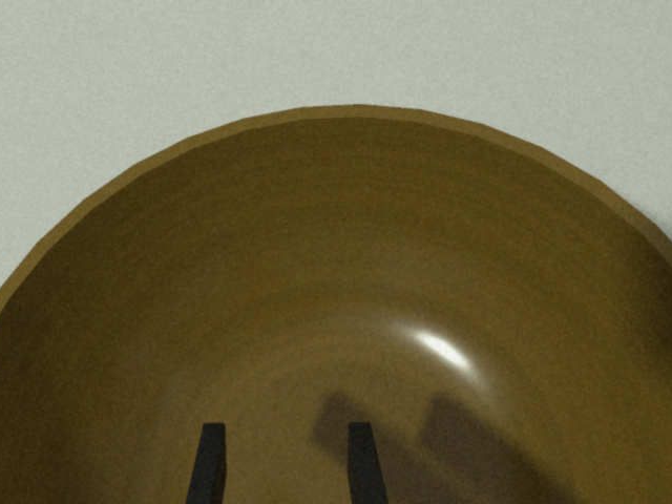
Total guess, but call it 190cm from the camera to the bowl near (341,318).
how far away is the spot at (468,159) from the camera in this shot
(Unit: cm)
About 13.3cm
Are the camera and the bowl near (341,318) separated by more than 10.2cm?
Yes
